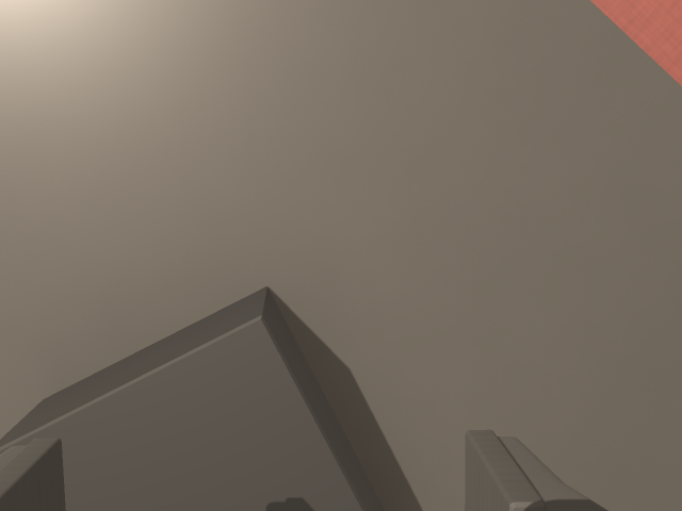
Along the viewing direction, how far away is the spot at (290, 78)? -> 229mm
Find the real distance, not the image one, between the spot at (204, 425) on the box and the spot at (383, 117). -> 120mm
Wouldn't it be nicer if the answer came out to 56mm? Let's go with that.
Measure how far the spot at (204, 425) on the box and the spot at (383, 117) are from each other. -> 120mm
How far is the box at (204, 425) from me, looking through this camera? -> 191mm
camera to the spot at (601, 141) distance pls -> 241mm
